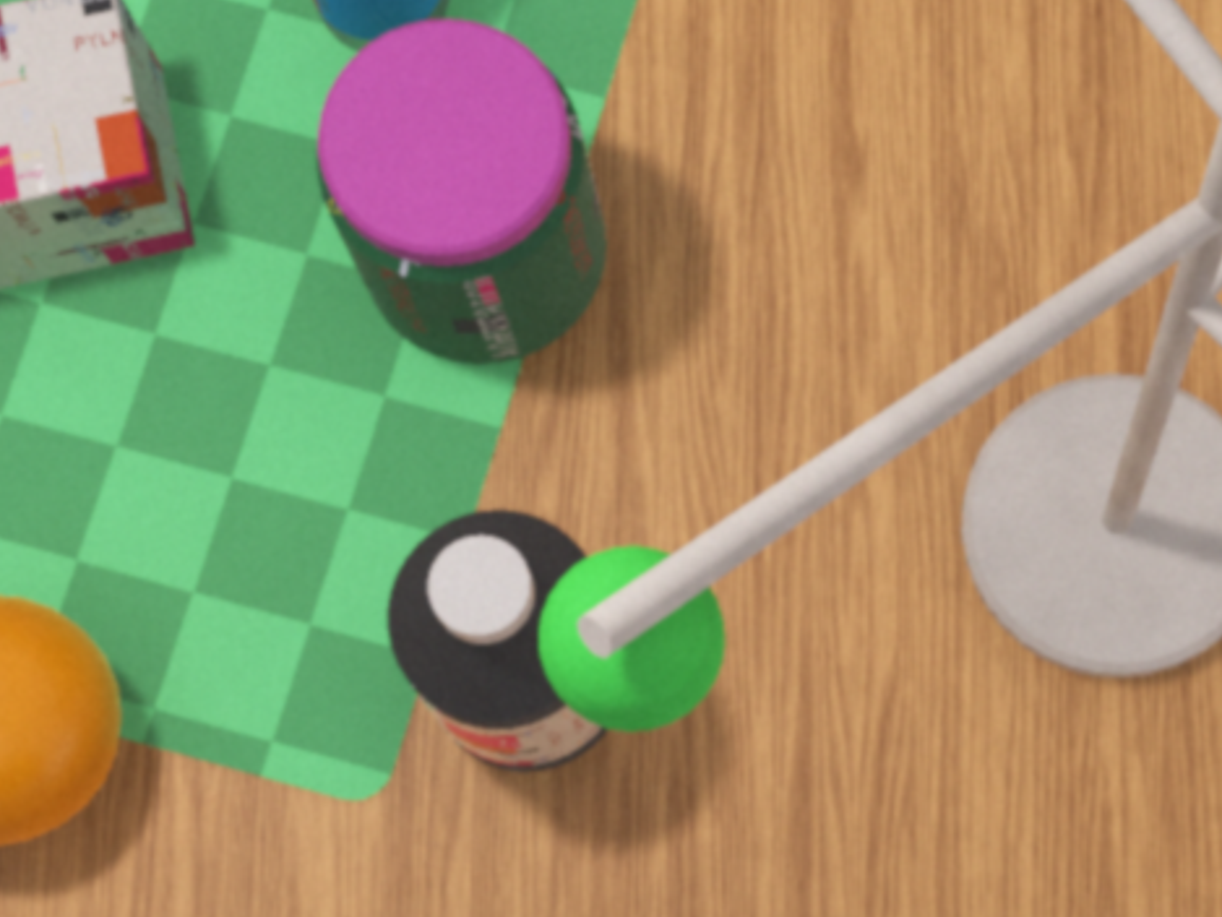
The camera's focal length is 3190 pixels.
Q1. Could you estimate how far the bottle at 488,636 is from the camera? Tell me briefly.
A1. I'd estimate 94.6 centimetres.

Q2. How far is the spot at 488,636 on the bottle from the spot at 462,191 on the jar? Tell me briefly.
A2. They're about 14.7 centimetres apart.

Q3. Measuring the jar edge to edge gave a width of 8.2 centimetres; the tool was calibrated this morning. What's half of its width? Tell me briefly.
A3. It works out to 4.1 centimetres.

